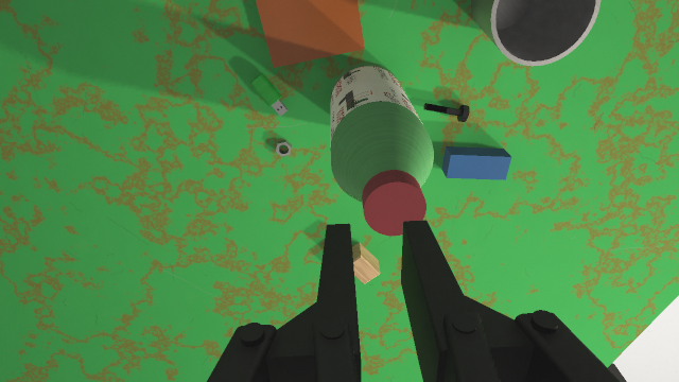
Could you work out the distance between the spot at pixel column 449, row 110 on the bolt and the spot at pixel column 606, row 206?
20.2 centimetres
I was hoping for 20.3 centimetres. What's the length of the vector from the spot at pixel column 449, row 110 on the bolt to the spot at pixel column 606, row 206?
20.2 centimetres
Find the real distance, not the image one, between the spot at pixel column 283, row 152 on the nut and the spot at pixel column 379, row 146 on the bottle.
17.9 centimetres
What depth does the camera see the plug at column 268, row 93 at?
35 centimetres
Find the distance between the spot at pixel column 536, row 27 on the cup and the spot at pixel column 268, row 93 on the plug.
21.1 centimetres
